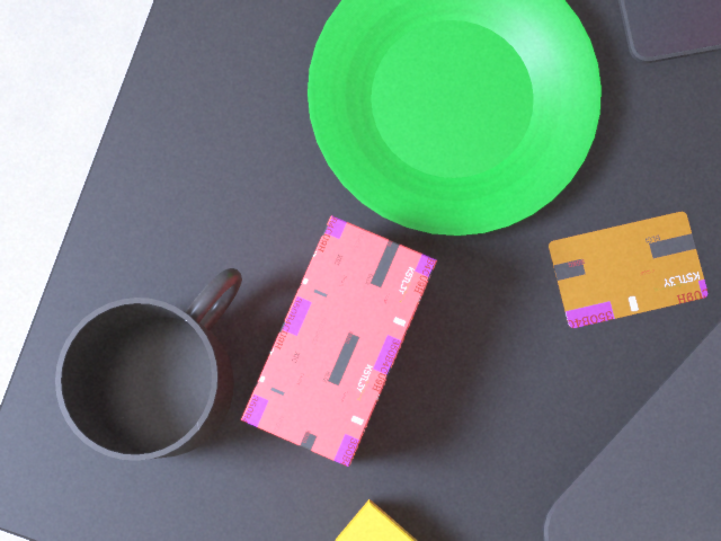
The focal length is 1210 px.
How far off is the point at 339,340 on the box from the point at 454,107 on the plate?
Roughly 17.8cm in a straight line.
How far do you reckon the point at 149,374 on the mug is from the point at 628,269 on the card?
~29.3cm
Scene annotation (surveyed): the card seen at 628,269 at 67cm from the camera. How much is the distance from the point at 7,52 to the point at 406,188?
75.4cm
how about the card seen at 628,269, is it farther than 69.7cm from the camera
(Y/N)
N
